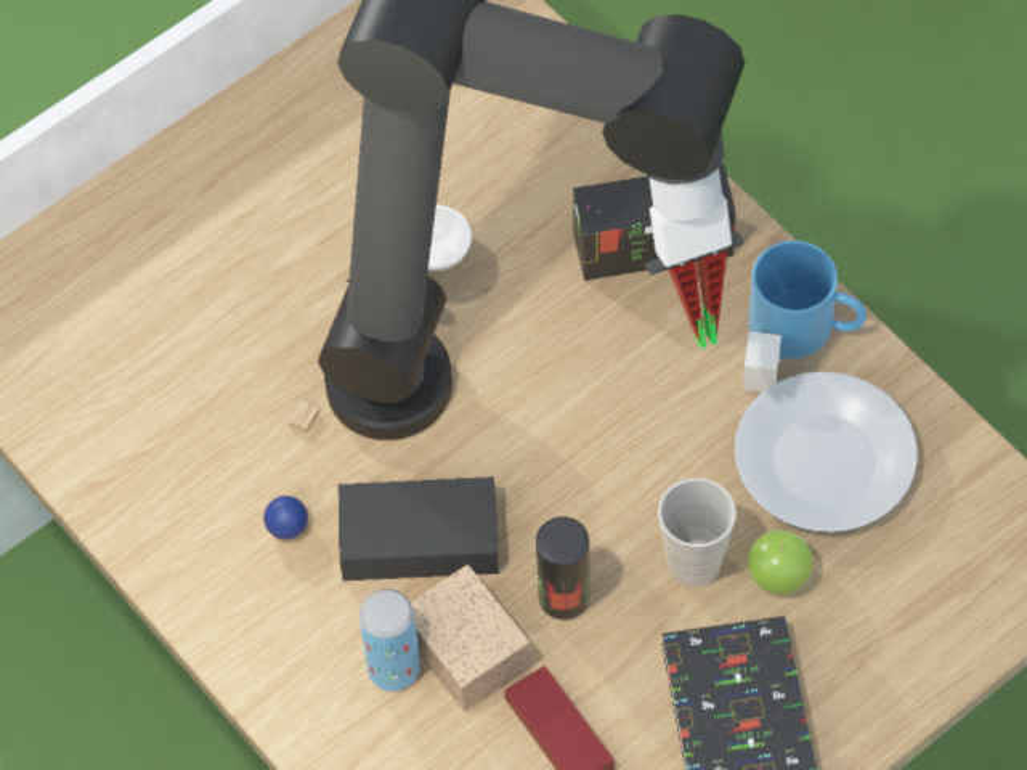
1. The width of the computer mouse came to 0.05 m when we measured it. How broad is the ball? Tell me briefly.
Around 0.04 m, I'd say.
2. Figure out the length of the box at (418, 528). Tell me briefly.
around 0.16 m
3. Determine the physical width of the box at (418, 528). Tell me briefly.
I'd estimate 0.1 m.
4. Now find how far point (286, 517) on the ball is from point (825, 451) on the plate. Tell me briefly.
Roughly 0.57 m.
